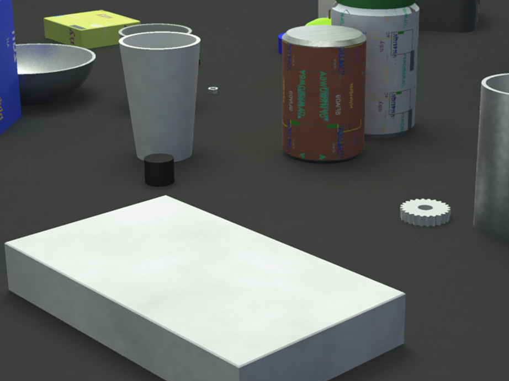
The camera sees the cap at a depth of 95.1 cm.
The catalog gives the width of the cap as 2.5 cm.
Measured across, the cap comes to 2.5 cm.
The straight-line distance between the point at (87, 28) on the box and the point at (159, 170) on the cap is 54.2 cm.
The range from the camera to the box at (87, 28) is 147.4 cm.
